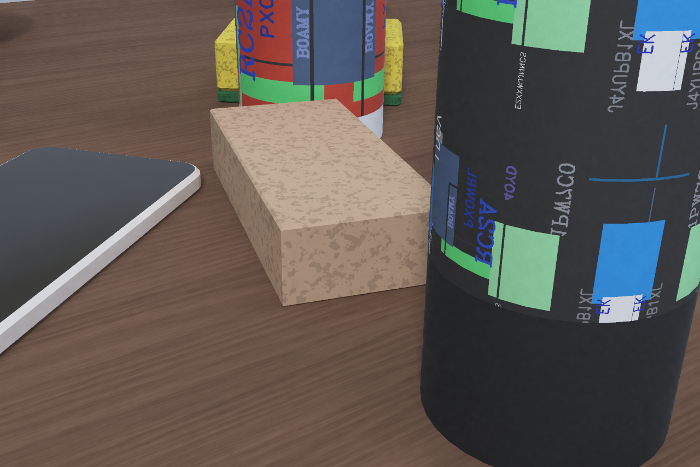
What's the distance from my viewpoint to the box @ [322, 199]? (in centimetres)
25.2
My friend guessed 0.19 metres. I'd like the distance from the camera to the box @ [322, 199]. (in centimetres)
25.2
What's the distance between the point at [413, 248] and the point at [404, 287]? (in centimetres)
1.3
